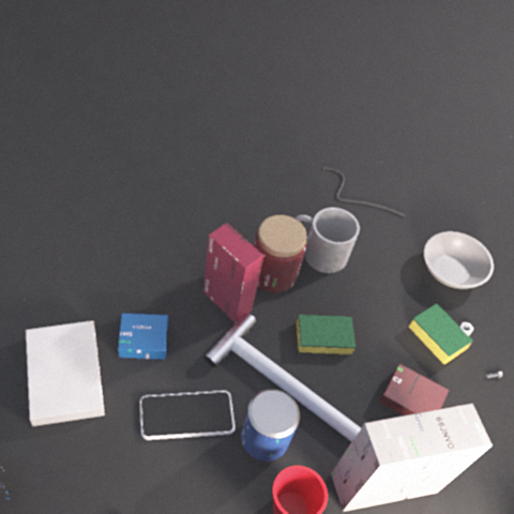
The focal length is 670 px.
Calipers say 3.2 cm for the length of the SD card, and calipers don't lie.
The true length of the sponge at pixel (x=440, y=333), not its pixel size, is 8.8 cm.
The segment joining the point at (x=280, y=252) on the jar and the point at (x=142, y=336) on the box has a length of 26.9 cm.
